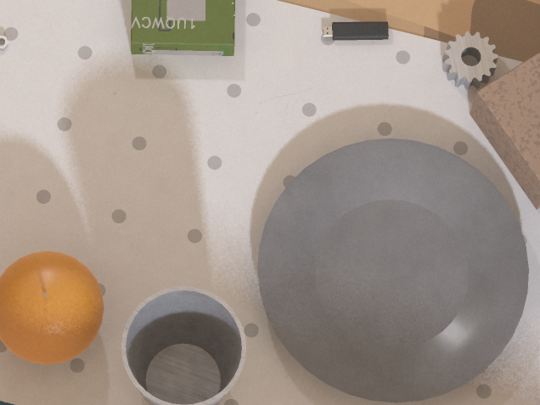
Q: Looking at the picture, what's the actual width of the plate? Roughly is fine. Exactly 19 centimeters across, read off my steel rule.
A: 19 centimeters
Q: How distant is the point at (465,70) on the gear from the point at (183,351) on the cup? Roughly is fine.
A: Around 29 centimeters
